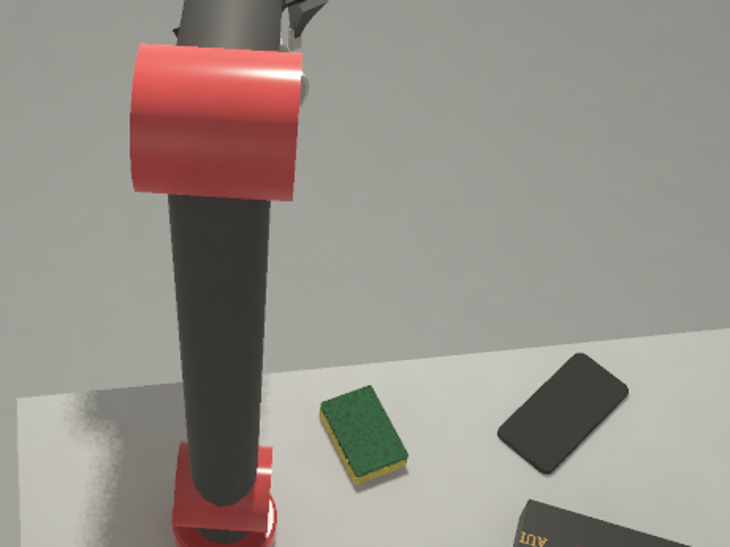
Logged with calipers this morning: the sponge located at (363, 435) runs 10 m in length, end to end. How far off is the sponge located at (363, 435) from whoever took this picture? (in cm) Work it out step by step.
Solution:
10 m can't be right, so I'll go by the picture.
Actual size ≈ 10.1 cm
Edges: (343, 394), (383, 474)
Apparent size = √((383 - 343)² + (474 - 394)²) = 89 px
Focal length ≈ 1140 px
Distance from the camera = focal length · actual size / apparent size = 1140 · 10.1 / 89 = 129.4 cm
